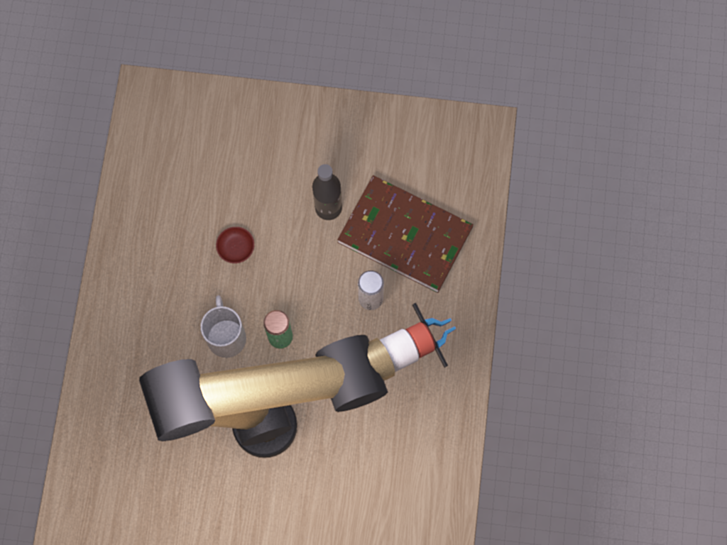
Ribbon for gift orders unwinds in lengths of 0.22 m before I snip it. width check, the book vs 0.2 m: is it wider No.
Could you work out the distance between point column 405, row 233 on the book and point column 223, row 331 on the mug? Approximately 0.44 m.
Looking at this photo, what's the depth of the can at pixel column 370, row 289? About 2.8 m.
